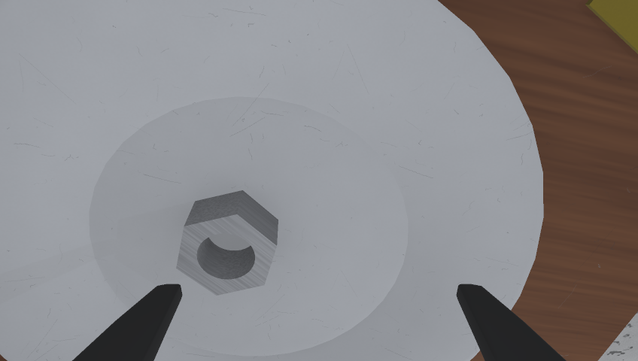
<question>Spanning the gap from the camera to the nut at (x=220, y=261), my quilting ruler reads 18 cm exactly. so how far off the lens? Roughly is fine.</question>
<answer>18 cm, as you mentioned.</answer>
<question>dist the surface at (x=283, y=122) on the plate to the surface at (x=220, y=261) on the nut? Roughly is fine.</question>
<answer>It comes to 7 cm.</answer>
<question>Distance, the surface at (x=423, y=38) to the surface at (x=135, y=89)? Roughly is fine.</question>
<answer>Straight line: 11 cm.</answer>
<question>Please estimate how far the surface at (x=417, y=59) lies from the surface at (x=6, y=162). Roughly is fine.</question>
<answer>I get 16 cm.</answer>
